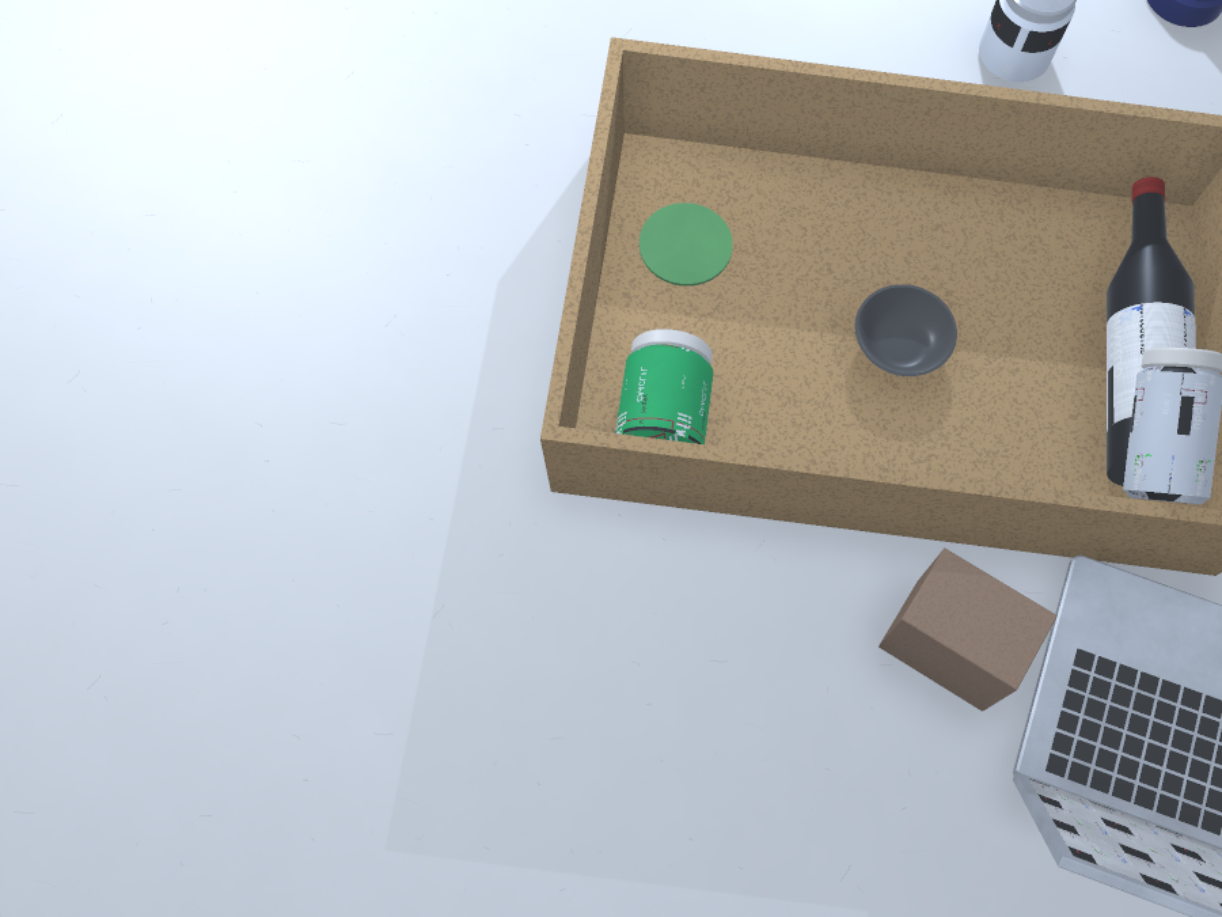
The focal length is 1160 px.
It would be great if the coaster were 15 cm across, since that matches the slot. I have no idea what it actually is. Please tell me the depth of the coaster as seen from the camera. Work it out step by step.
Actual span ≈ 8.9 cm
Edge pixels: (640, 244), (732, 244)
Span in pixels = 732 - 640 = 92 px
Depth = focal length · actual span / span in pixels = 1160 · 8.9 / 92 = 112.2 cm
